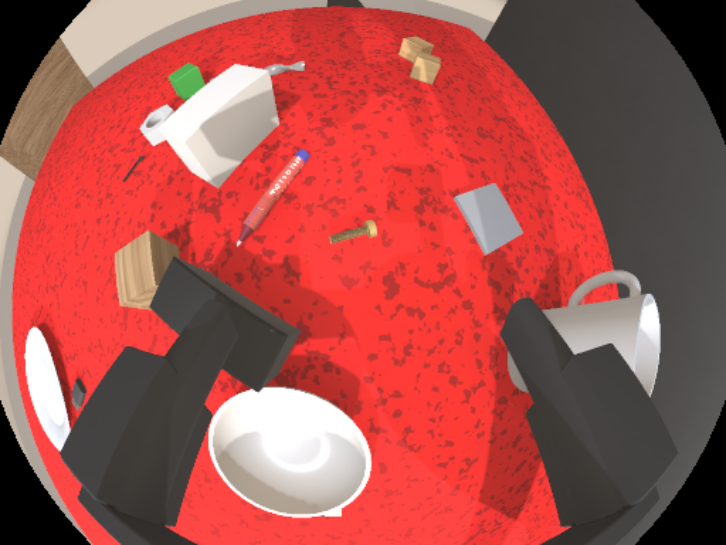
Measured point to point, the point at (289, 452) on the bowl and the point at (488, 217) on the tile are 231 mm apart.
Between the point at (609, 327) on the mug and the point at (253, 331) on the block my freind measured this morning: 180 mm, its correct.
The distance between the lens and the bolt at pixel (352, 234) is 151 mm.
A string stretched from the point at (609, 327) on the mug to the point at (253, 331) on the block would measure 180 mm.
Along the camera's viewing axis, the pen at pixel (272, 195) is 148 mm out.
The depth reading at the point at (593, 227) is 207 mm.
